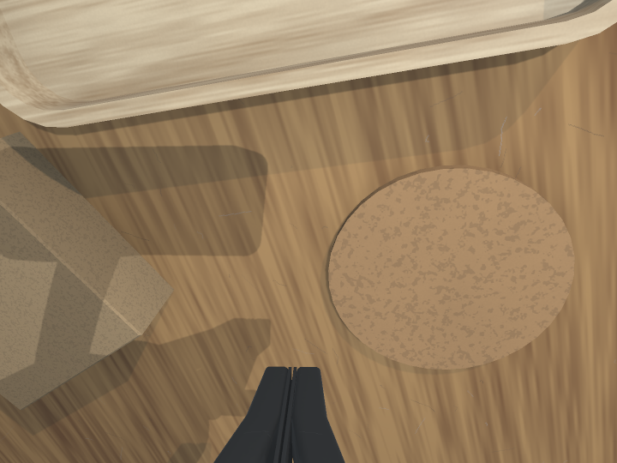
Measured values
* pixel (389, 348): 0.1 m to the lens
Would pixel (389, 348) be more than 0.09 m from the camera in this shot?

Yes.

